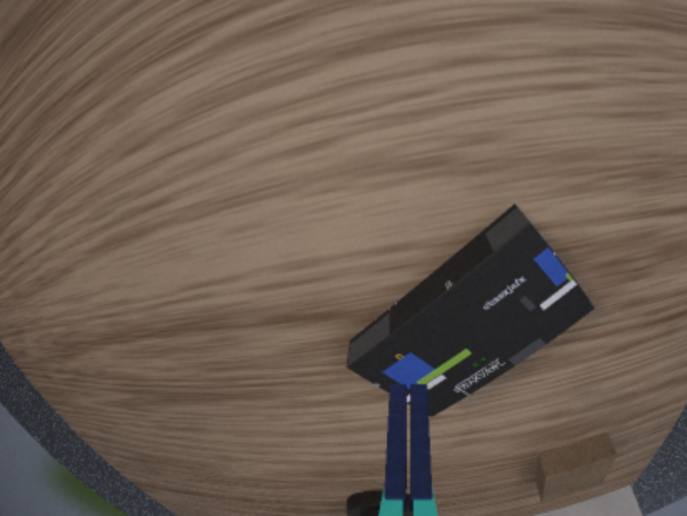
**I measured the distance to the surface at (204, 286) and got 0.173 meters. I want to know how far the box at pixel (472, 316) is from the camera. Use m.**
0.137

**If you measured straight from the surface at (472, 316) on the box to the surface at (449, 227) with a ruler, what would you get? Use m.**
0.038

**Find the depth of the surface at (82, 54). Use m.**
0.119

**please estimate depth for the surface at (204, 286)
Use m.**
0.173

